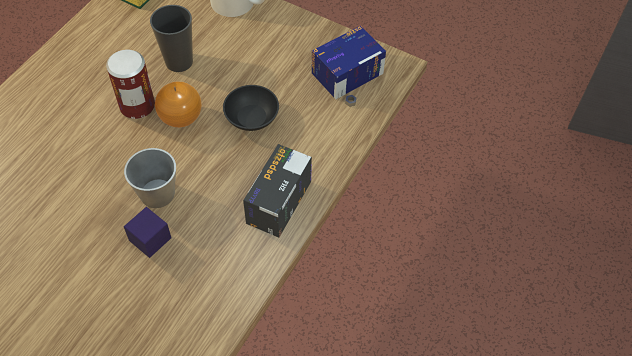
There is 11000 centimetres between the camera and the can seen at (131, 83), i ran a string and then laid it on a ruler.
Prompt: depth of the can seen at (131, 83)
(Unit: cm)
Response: I think there's been a mix-up: it looks like 132 centimetres, not 11000 centimetres.

